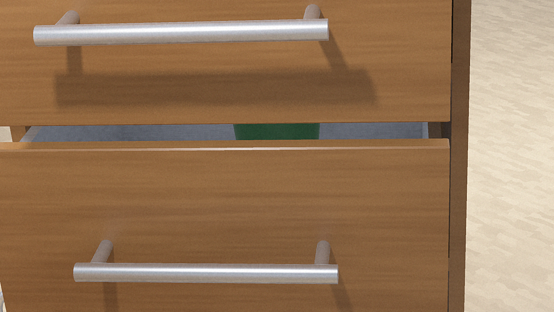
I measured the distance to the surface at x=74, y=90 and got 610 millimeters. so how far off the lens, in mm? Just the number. 610
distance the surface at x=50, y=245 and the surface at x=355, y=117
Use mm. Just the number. 218
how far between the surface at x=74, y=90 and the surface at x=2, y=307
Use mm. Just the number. 647
